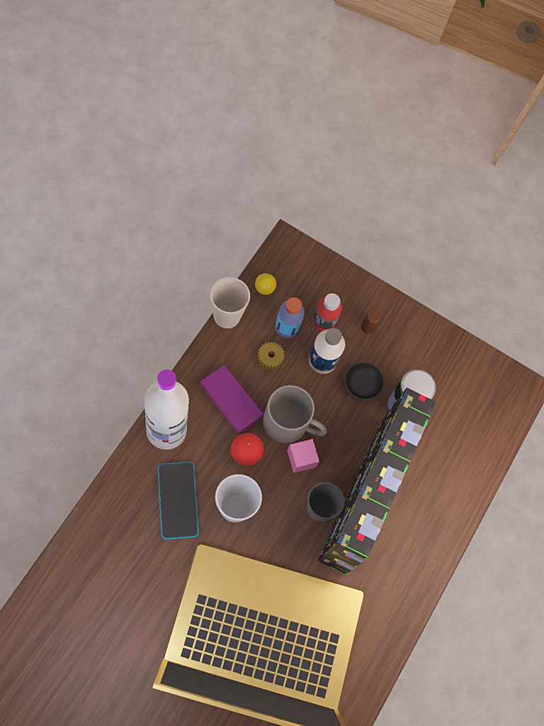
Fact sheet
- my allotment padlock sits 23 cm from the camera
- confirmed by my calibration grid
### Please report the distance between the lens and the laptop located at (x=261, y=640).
166 cm.

